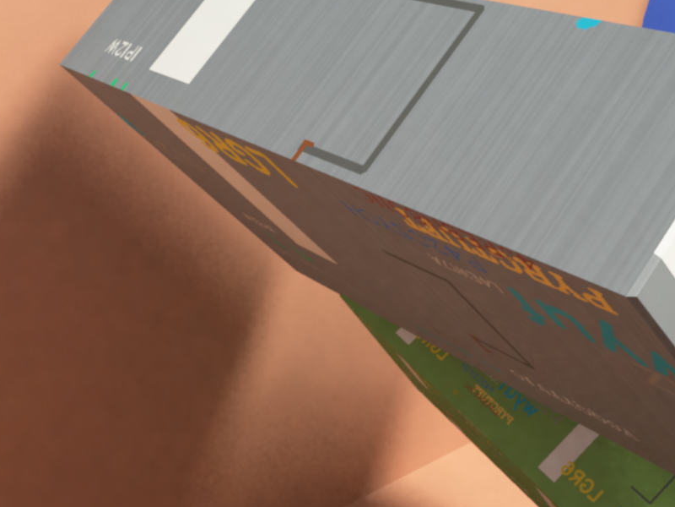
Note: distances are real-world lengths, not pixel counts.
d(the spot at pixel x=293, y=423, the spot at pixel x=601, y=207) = 10 inches
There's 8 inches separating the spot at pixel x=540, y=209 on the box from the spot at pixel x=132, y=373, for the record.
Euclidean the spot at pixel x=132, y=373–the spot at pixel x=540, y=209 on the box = 8 inches
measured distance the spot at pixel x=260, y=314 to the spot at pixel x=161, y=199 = 2 inches
